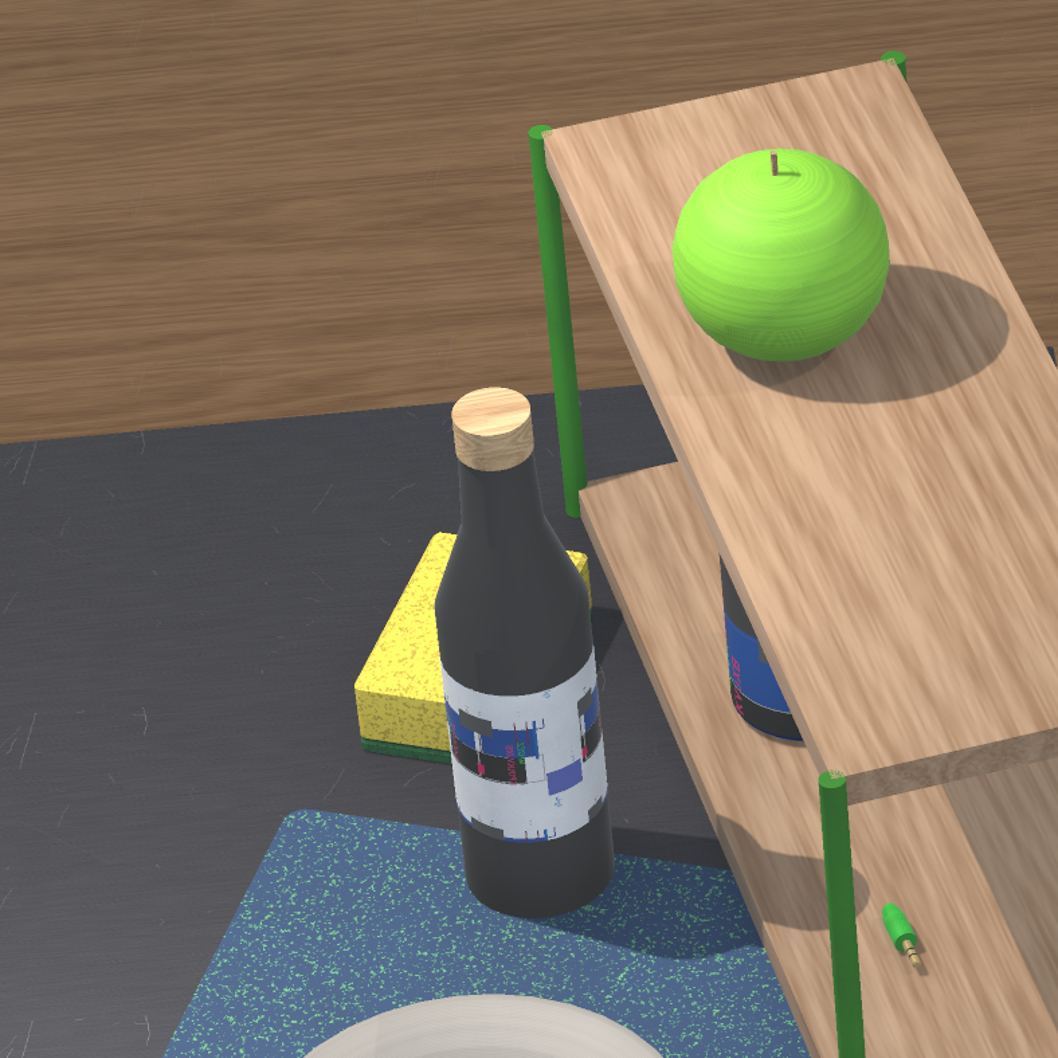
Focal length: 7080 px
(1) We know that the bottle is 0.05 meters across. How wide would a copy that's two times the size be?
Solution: 0.1 meters
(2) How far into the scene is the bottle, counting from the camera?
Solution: 2.33 meters
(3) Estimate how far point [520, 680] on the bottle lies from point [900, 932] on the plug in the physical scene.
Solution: 0.15 meters
